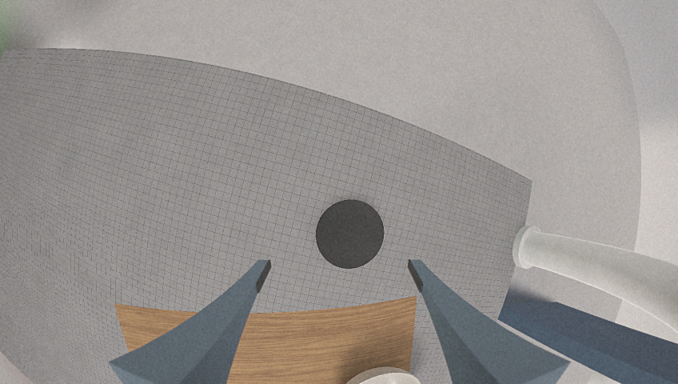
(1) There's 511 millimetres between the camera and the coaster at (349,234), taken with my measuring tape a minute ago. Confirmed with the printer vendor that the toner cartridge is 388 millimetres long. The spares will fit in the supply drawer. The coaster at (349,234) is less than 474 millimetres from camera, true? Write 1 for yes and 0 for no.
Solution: 0
